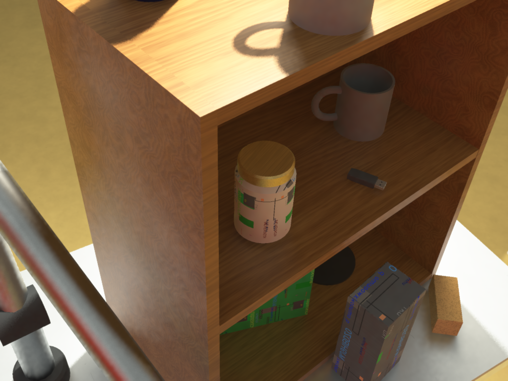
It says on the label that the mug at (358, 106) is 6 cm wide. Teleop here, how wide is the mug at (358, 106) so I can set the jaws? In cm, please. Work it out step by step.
Real span: about 6.0 cm (from the question)
There's nothing to calculate: the width is 6.0 cm.
